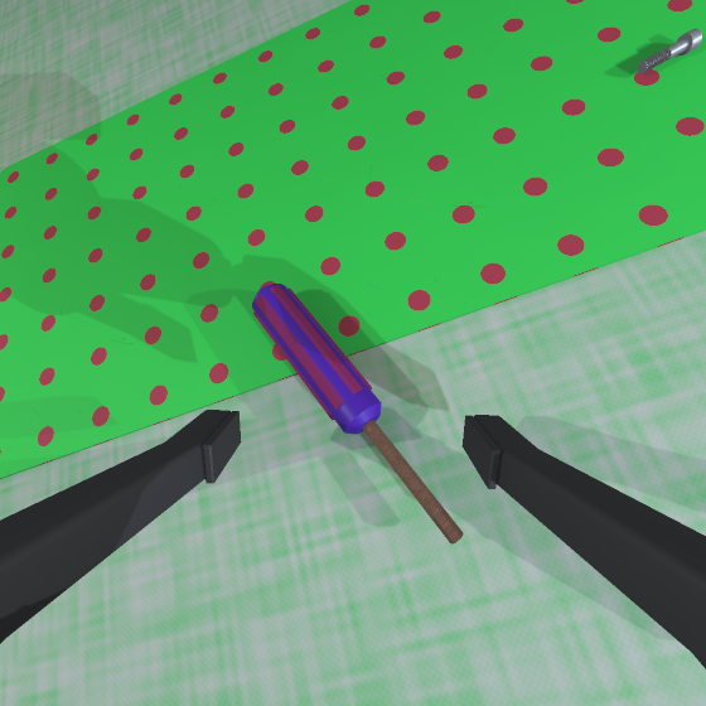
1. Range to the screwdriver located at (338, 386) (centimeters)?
12.8 cm.
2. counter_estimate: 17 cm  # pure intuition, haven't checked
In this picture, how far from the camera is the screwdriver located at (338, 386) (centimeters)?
12.8 cm.
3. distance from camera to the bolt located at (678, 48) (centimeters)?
15 cm.
